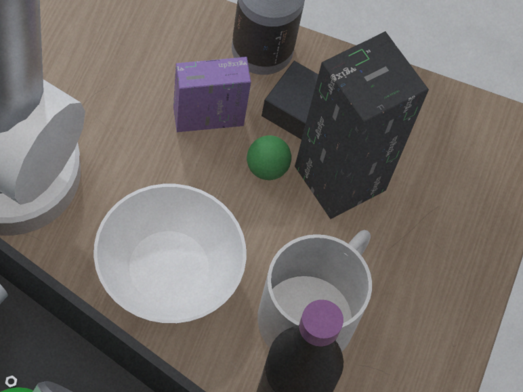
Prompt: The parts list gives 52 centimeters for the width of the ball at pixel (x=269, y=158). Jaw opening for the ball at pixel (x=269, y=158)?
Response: It looks closer to 4.1 centimeters, so I'd double-check that 52 centimeters.

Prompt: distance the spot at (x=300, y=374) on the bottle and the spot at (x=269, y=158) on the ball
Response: That's roughly 28.2 centimeters.

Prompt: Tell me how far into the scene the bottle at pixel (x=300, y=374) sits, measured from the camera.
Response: The camera is 92.9 centimeters from the bottle at pixel (x=300, y=374).

